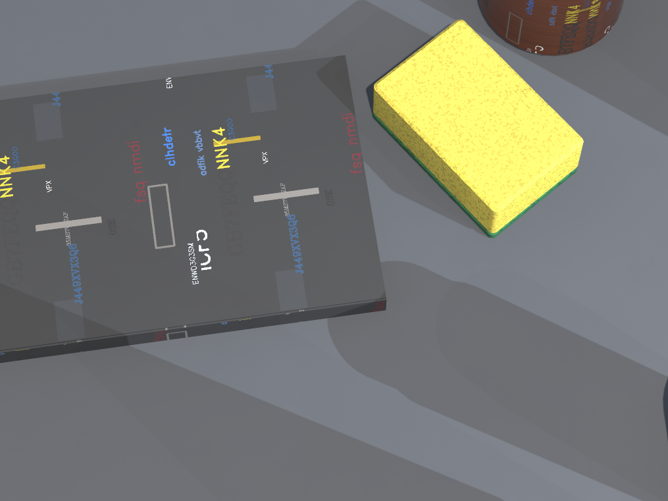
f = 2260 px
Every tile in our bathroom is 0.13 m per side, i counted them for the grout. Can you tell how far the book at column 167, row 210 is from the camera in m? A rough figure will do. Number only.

1.3

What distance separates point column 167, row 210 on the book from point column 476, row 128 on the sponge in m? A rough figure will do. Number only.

0.2

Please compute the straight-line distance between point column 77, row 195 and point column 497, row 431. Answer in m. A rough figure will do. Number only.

0.3

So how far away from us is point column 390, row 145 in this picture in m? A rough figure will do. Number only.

1.3

